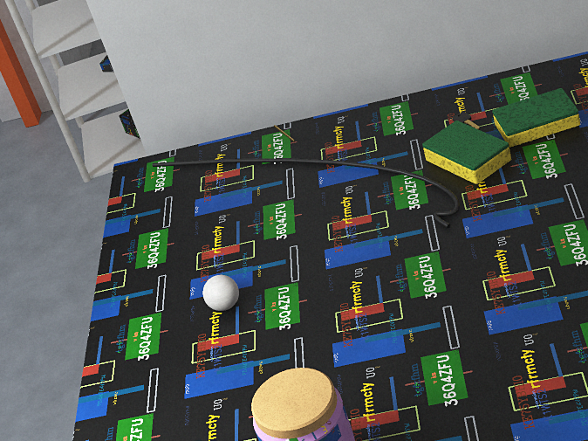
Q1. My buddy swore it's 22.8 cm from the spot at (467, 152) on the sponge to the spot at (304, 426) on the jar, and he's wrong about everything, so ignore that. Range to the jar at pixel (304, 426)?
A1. 116.8 cm

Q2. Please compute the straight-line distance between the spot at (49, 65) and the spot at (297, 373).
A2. 228.5 cm

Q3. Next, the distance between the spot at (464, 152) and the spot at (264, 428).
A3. 54.5 cm

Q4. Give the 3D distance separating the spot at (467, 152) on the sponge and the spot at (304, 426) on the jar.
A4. 53.9 cm

